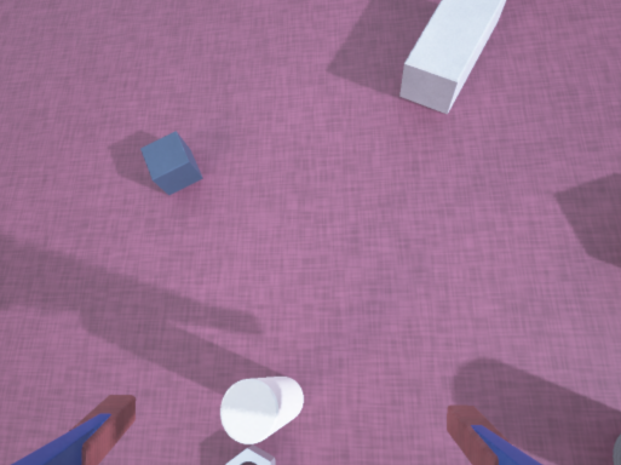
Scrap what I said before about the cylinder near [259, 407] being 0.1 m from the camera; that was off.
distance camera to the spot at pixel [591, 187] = 0.205 m.
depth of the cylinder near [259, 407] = 0.133 m.
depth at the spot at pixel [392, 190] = 0.216 m.
